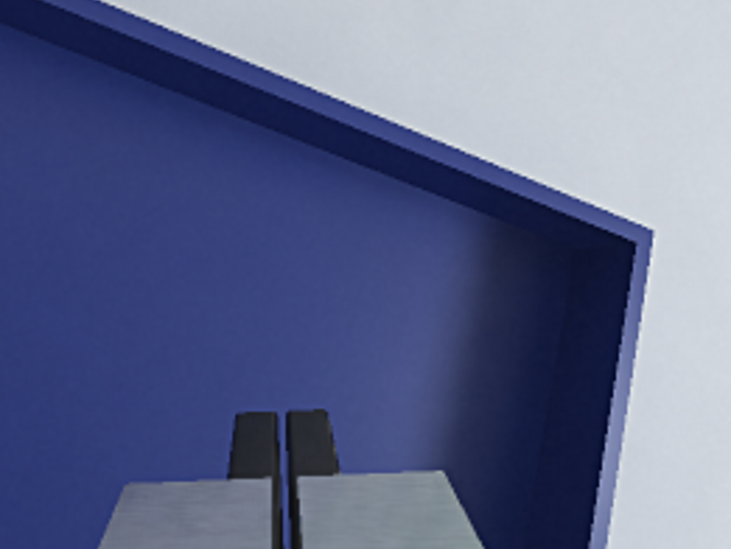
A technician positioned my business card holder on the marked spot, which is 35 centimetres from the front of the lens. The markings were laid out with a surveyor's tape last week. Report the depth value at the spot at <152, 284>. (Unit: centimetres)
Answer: Roughly 25.8 centimetres.
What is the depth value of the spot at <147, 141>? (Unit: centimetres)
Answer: Roughly 25.9 centimetres.
